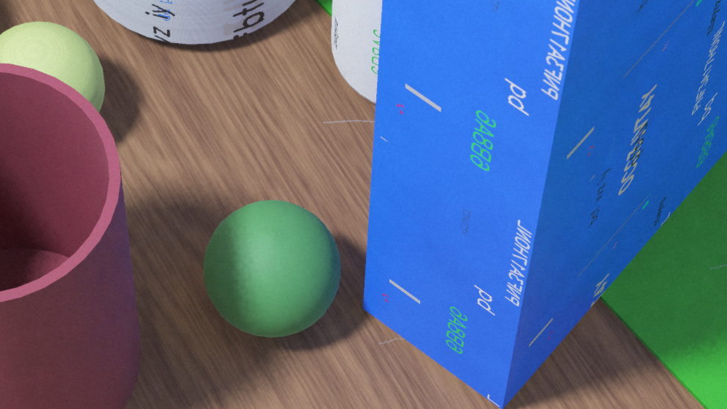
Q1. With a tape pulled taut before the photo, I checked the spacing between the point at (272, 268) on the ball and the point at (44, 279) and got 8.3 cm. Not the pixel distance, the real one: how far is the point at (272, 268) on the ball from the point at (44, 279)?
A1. 8.3 cm

